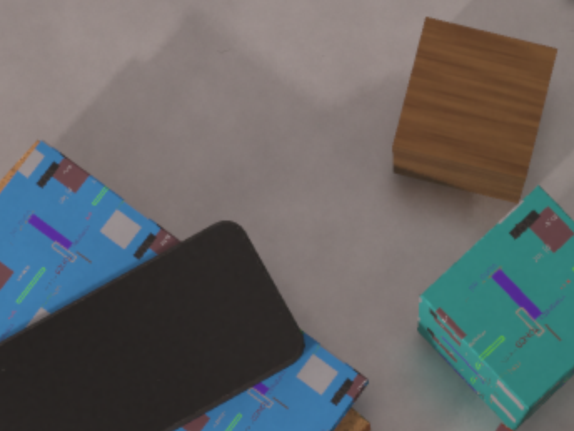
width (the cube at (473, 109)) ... 6.5 centimeters.
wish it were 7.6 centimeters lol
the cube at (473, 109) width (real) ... 6.5 centimeters.
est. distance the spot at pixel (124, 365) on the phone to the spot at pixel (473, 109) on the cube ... 20.2 centimeters.
